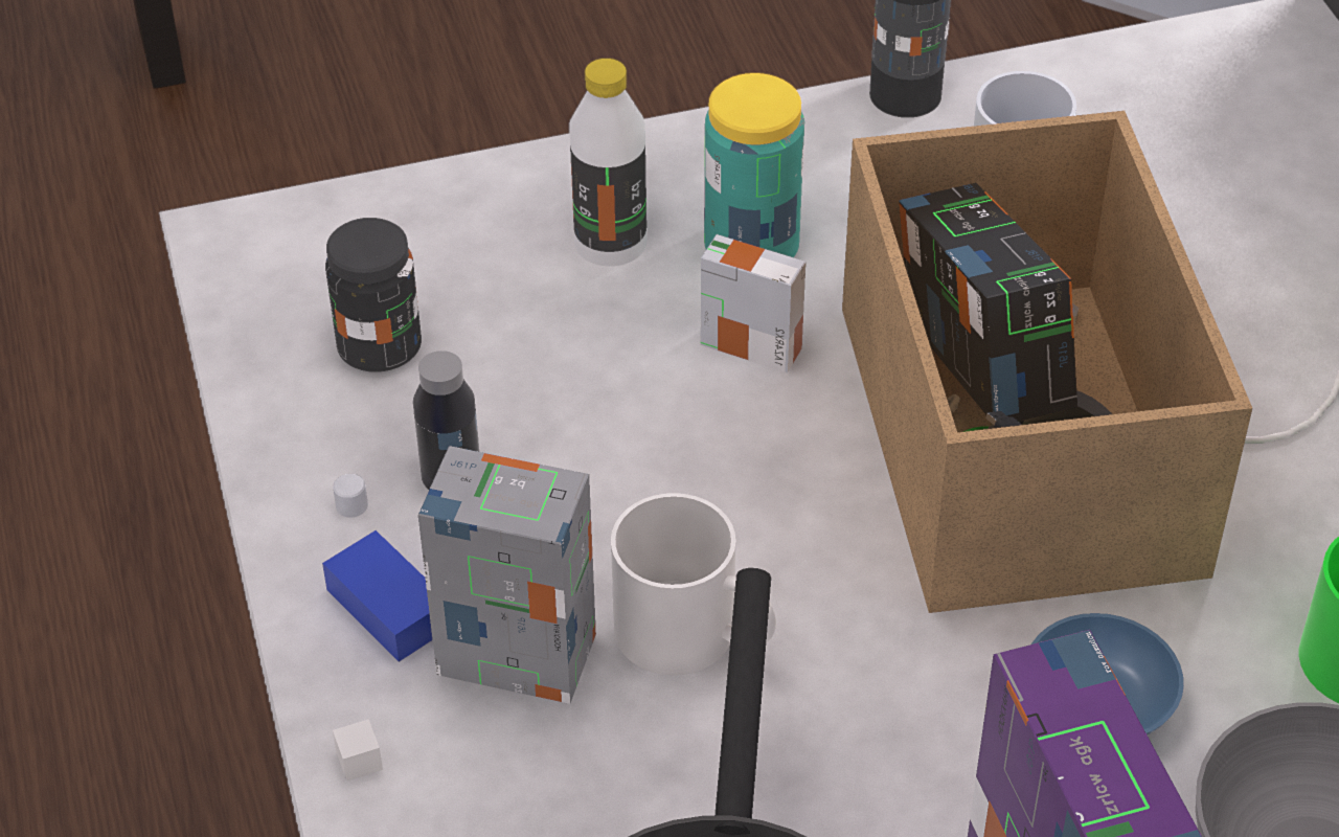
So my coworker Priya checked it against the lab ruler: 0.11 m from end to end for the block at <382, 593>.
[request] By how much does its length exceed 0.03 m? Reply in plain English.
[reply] That comes to 0.08 m.
